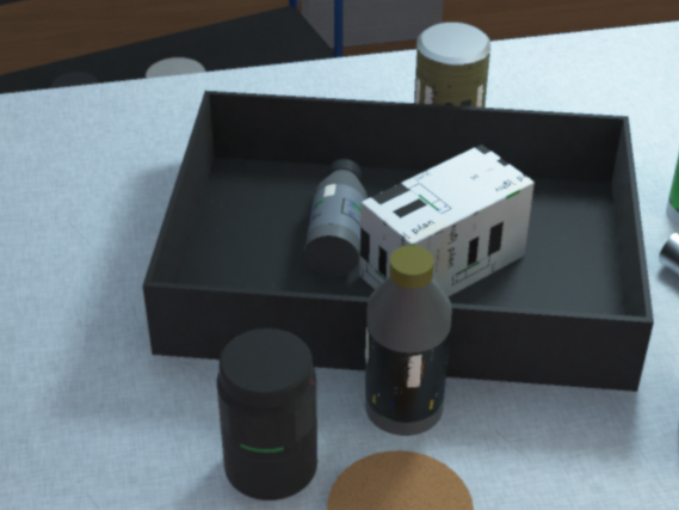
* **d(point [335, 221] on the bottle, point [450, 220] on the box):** 10.5 cm
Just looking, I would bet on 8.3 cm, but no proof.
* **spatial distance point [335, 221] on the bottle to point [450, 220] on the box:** 10.5 cm
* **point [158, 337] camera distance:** 98.2 cm
